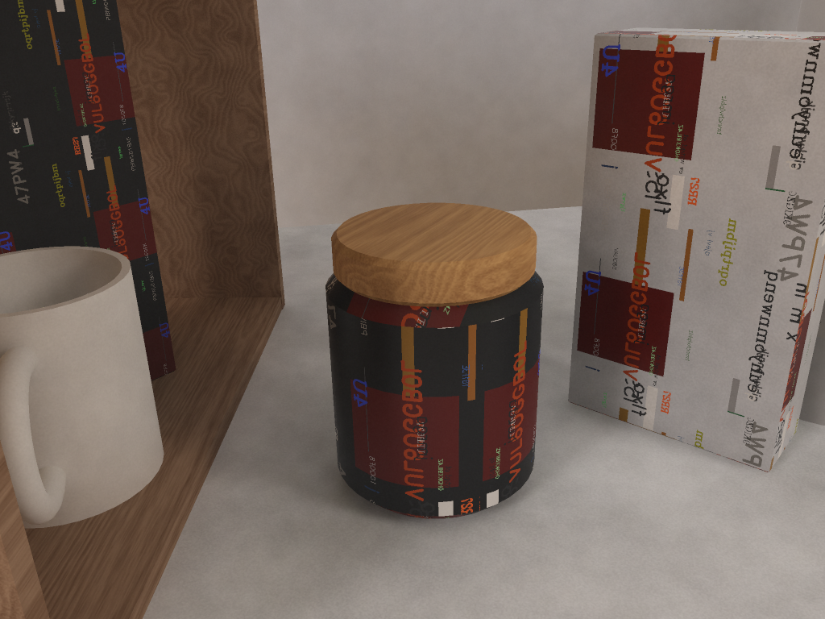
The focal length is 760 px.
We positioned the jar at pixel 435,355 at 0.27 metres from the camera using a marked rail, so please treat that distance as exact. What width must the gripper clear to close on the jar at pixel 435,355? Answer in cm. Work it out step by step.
Distance from the camera ≈ 27.0 cm (your figure)
Edge pixels: (330, 361), (539, 361)
Size in the image = 539 - 330 = 209 px
Physical size = distance from the camera * size in the image / focal length = 27.0 * 209 / 760 = 7.4 cm
